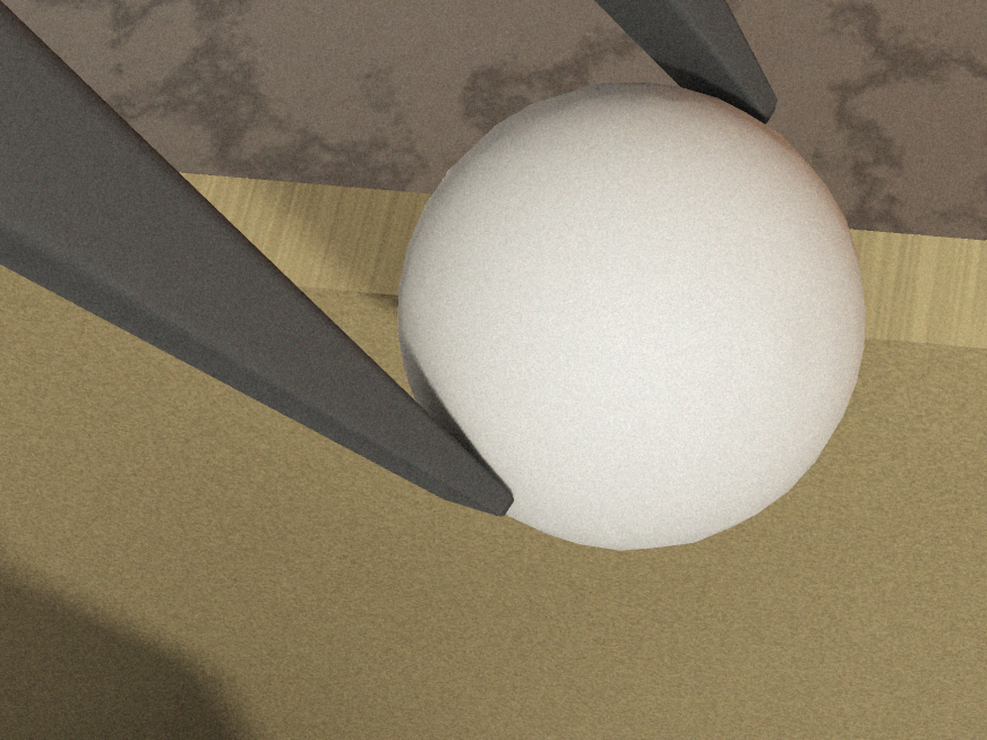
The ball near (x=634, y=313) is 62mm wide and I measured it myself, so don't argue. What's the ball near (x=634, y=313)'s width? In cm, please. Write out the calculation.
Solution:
Physical size = 6.2 cm, as given
Answer: 6.2 cm
